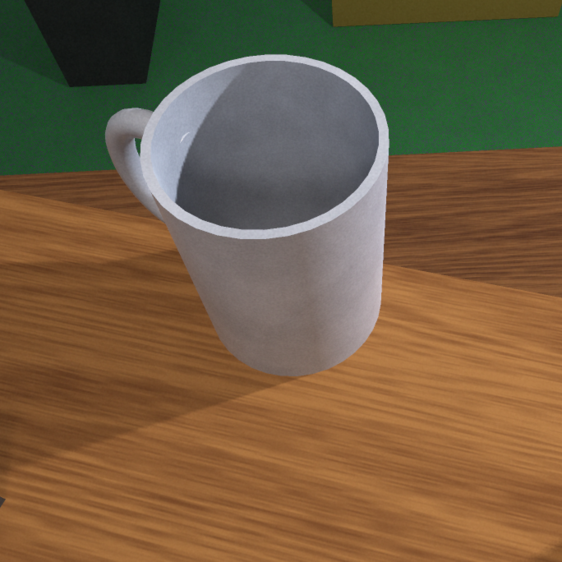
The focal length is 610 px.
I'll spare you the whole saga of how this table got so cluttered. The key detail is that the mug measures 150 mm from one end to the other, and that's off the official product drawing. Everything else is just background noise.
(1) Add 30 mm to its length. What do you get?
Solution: 180 mm
